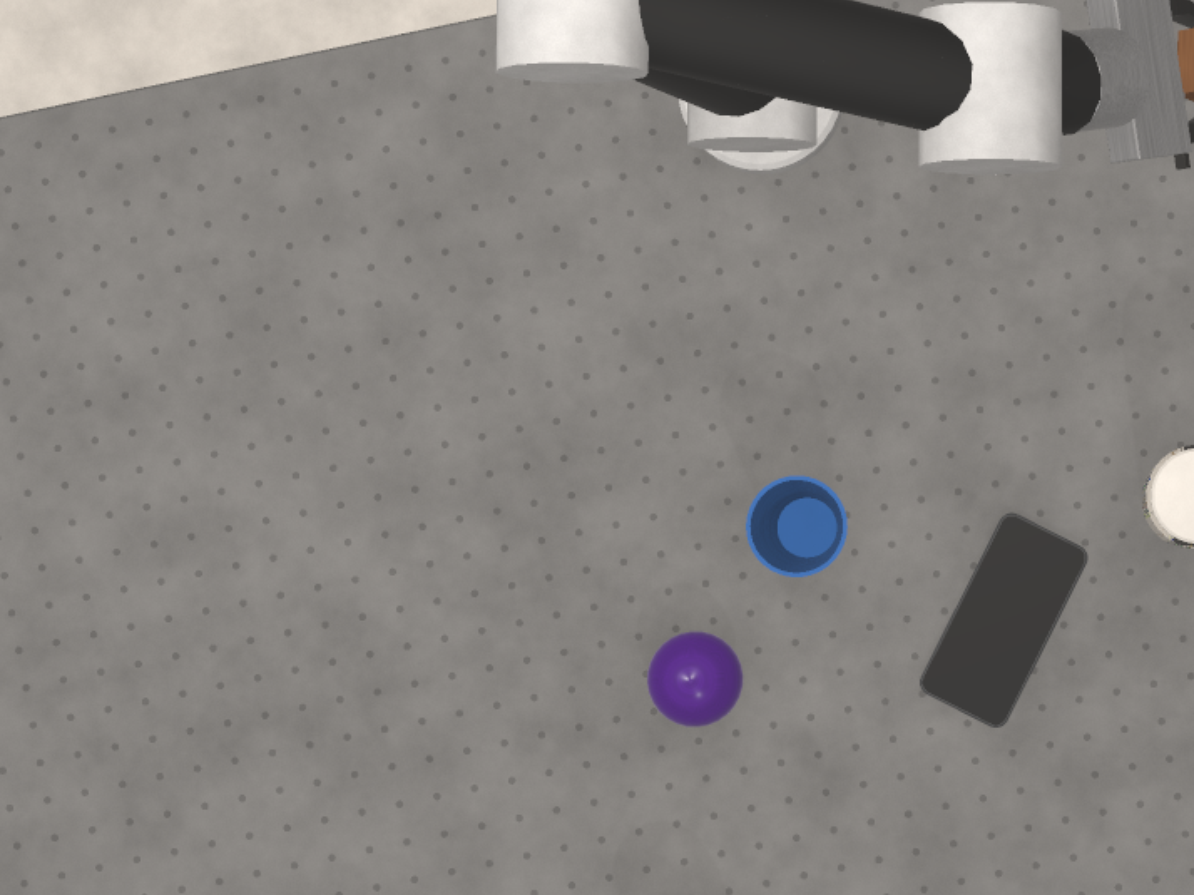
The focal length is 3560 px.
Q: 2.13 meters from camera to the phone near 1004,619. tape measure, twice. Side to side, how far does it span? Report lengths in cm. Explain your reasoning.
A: Distance from the camera = 213.0 cm, as given
Edge pixels: (960, 598), (1045, 641)
Size in pixels = sqrt((1045 - 960)**2 + (641 - 598)**2) = 95 px
Physical size = distance from the camera * size in pixels / focal length = 213.0 * 95 / 3560 = 5.7 cm
